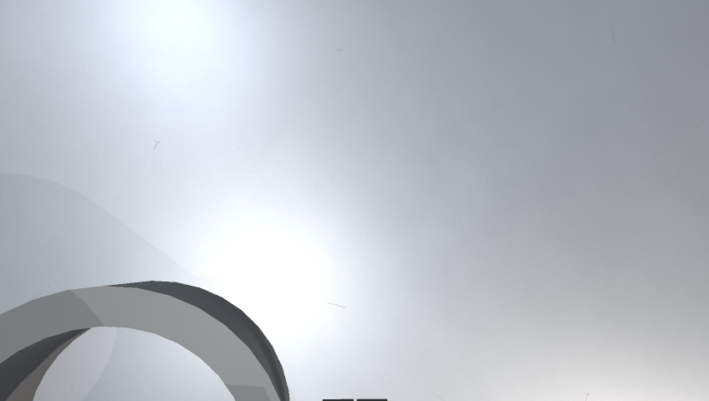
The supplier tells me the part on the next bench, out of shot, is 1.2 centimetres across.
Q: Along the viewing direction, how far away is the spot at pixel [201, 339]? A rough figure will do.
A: 13 centimetres
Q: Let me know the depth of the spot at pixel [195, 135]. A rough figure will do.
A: 18 centimetres
